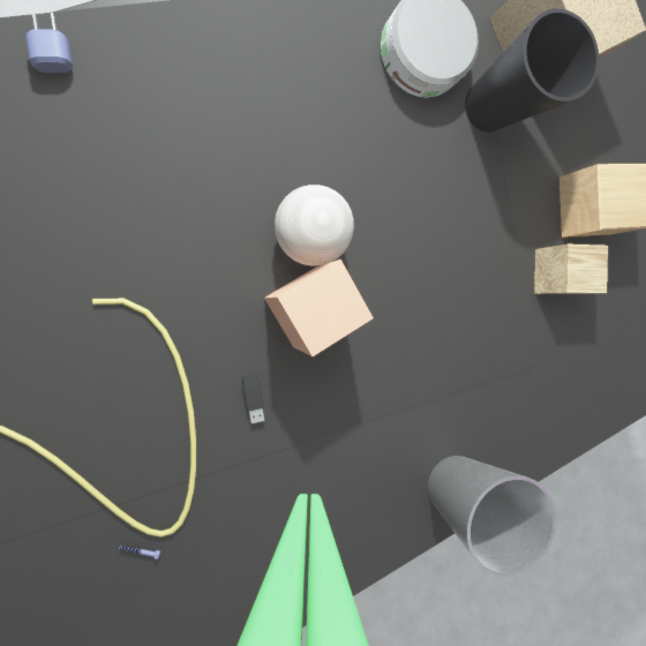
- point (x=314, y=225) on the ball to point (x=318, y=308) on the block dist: 2.6 inches
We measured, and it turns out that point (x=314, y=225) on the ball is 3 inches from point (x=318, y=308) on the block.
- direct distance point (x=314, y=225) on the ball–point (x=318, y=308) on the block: 3 inches
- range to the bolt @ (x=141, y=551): 18.7 inches
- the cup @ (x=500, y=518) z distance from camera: 20.7 inches
